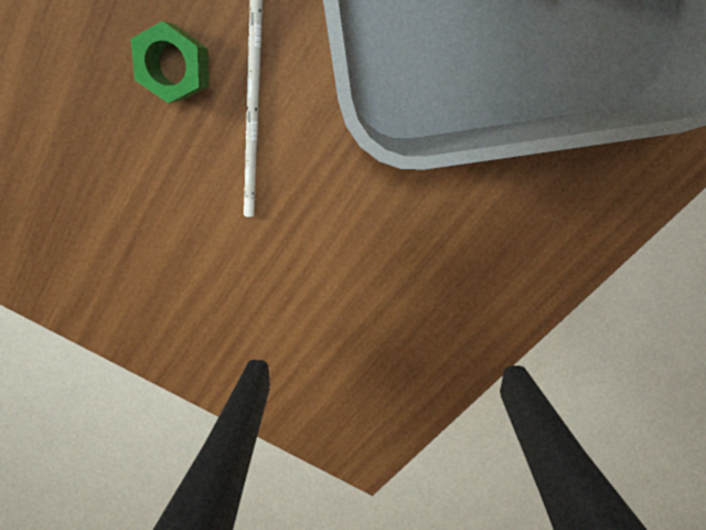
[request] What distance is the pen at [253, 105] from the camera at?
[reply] roughly 27.4 cm
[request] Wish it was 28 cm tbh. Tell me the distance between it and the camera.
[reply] roughly 27.4 cm
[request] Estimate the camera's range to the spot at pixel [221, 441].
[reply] roughly 9.8 cm
